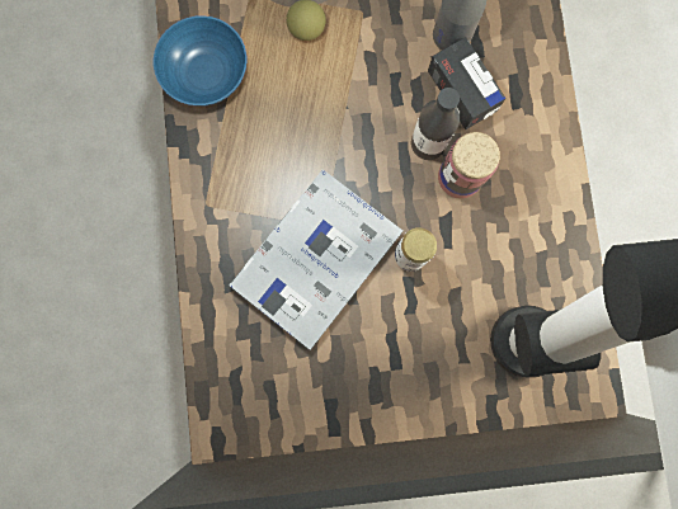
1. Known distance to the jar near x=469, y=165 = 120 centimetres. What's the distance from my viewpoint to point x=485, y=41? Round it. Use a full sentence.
Relative to the camera, point x=485, y=41 sits at a depth of 140 centimetres.
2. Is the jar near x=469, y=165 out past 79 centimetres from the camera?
Yep
